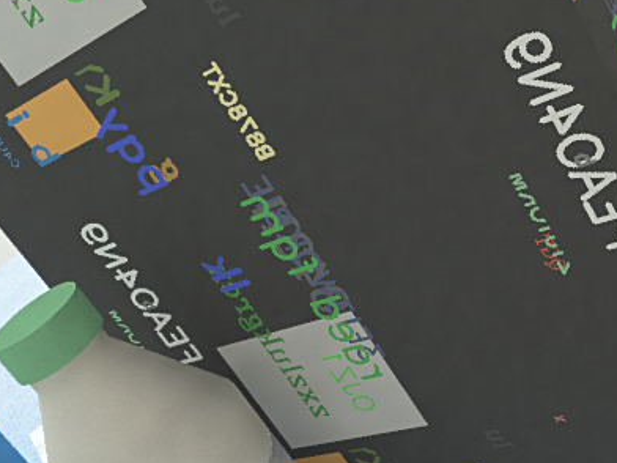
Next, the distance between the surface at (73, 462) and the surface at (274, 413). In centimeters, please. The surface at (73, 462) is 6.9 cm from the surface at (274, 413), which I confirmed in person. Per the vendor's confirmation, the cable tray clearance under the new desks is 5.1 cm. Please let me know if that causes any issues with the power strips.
6.9
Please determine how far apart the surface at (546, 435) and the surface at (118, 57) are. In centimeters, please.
14
